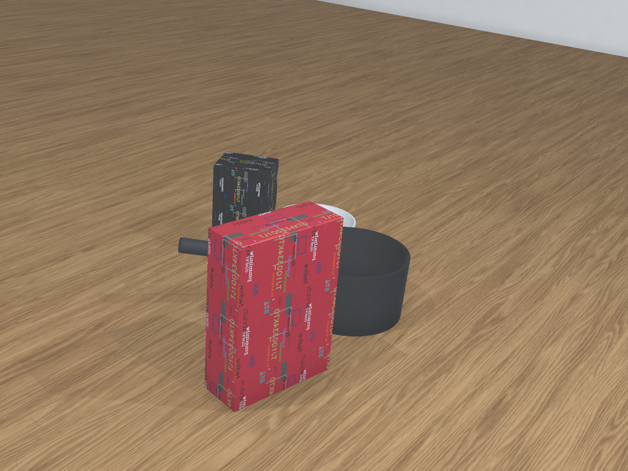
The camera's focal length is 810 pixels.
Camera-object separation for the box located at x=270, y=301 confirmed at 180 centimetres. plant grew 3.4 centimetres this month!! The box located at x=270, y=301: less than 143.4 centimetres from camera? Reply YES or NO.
NO

